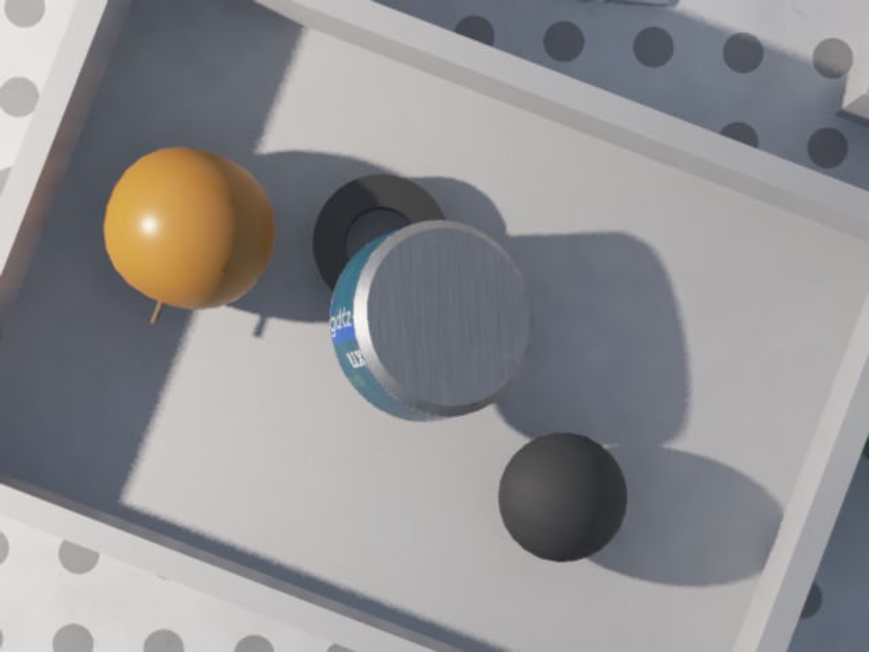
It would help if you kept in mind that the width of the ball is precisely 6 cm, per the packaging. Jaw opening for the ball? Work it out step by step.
Actual span: about 6.0 cm (your figure)
No estimate is needed, so the answer is 6.0 cm.
